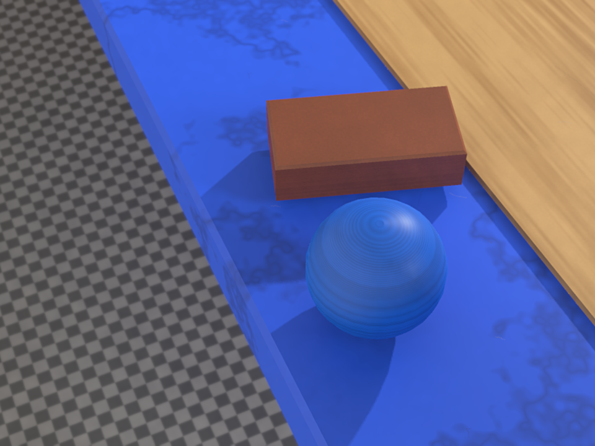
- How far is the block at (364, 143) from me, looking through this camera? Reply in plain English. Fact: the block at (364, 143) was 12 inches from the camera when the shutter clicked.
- Measured from the camera, the block at (364, 143) is 12 inches away.
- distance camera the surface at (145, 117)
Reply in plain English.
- The distance from the camera to the surface at (145, 117) is 14 inches.
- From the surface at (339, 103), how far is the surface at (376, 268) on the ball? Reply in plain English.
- The straight-line distance between the surface at (376, 268) on the ball and the surface at (339, 103) is 3 inches.
